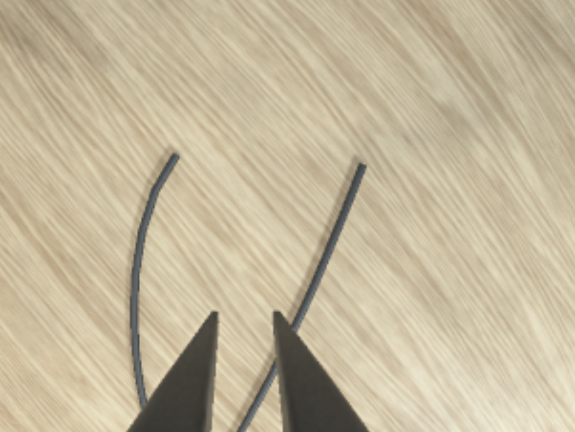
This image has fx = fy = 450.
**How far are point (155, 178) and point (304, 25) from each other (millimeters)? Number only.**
126

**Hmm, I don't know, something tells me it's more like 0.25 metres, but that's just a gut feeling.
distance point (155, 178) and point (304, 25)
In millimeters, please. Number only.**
126

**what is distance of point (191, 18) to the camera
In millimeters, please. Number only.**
245

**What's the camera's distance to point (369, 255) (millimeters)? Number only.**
258

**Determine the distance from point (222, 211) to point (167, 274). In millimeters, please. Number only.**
50

